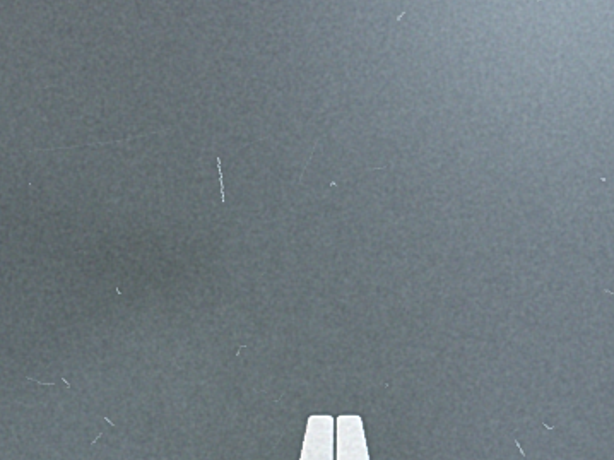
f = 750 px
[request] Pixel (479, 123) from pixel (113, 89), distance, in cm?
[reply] 14.6
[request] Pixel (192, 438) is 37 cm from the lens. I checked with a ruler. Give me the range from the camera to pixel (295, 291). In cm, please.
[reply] 33.7
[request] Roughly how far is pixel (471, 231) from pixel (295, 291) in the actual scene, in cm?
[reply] 8.2
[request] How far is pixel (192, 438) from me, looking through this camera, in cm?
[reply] 37
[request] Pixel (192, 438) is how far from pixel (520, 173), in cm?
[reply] 20.2
